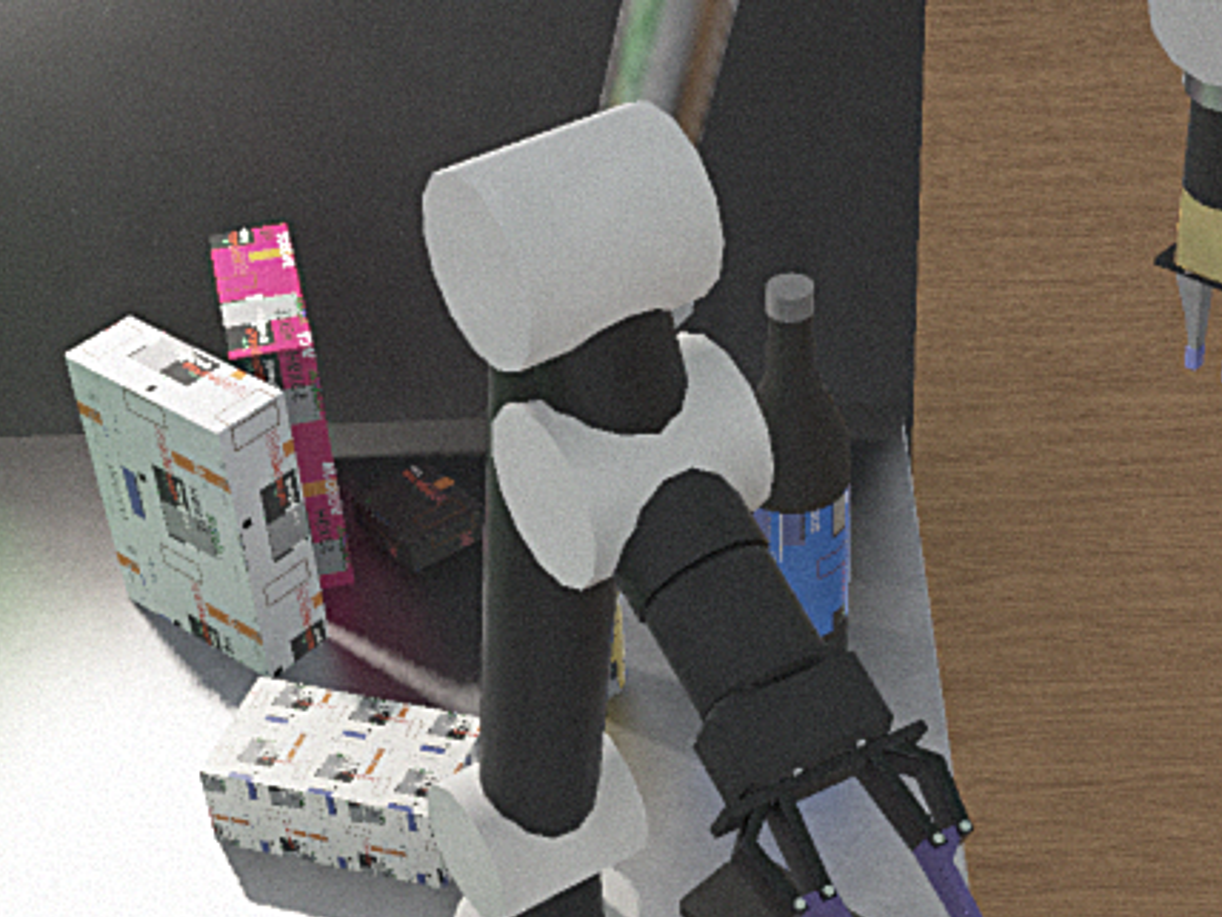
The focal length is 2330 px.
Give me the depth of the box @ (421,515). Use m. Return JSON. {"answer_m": 1.75}
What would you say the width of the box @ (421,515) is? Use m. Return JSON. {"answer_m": 0.08}
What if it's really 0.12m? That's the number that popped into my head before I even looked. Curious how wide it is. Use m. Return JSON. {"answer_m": 0.08}
